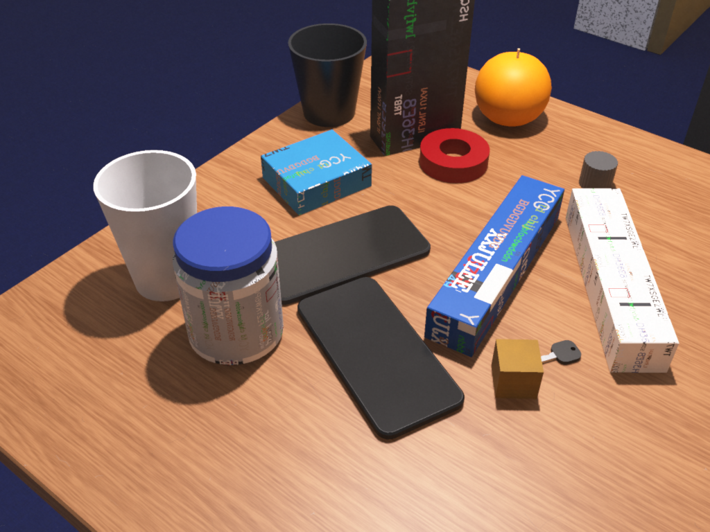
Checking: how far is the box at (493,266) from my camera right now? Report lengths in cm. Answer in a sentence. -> I'd say 66.9 centimeters.
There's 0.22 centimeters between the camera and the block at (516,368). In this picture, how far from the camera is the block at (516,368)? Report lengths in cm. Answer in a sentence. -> About 59.5 centimeters, going by the photo. Is 0.22 centimeters a typo?
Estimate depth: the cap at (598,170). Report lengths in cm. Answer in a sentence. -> The cap at (598,170) sits about 78.1 centimeters away.
